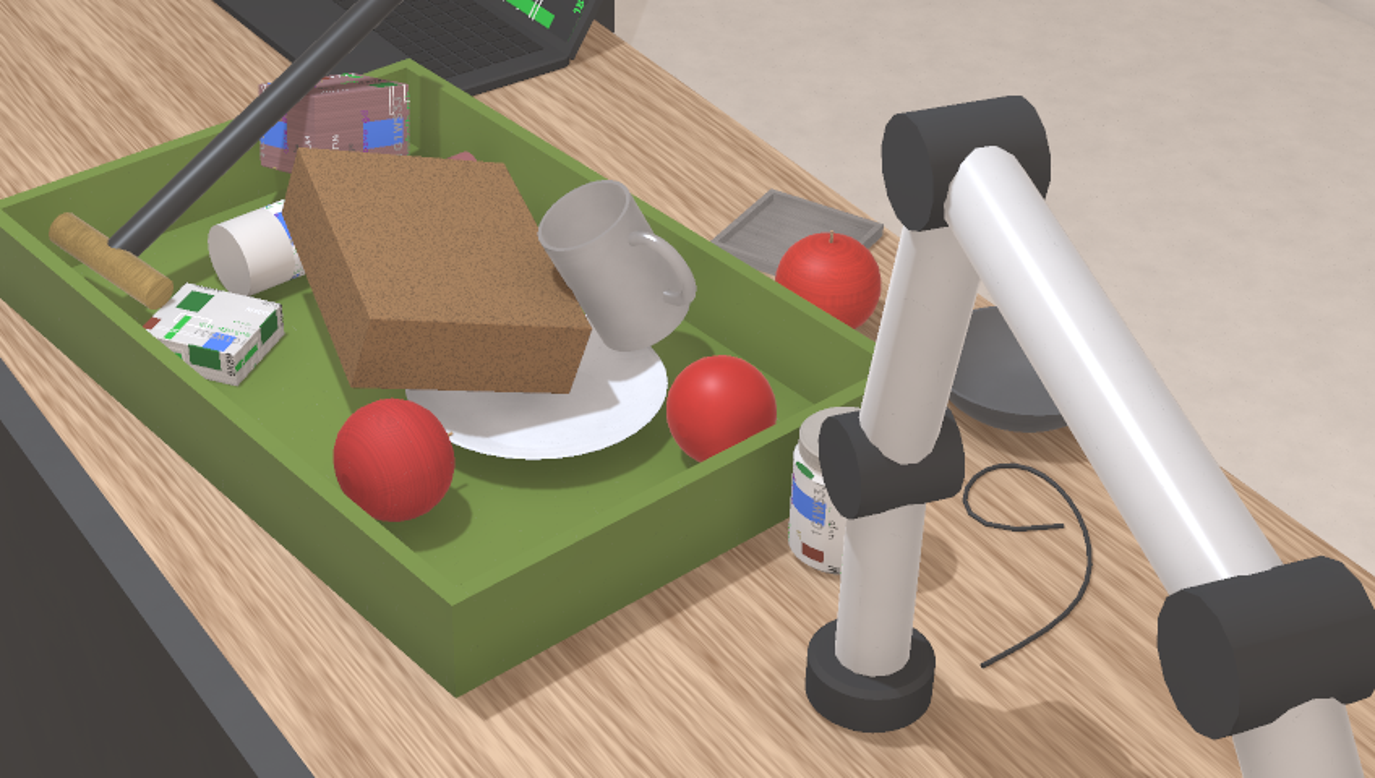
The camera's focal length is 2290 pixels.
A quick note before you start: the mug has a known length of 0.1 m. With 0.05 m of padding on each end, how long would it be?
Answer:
0.2 m
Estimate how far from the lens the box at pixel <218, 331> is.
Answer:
approx. 1.33 m
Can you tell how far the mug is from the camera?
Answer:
approx. 1.28 m
